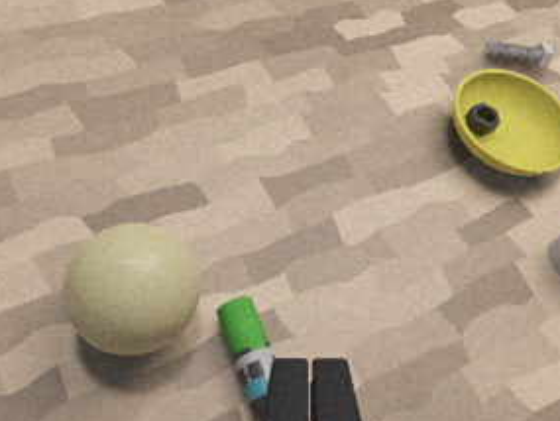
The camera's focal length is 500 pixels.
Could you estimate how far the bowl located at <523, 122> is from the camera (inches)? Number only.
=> 13.5
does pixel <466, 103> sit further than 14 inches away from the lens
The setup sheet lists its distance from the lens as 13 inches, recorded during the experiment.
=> no
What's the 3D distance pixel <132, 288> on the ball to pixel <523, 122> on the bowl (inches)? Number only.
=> 11.1
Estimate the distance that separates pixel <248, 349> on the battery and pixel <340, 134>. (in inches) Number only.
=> 6
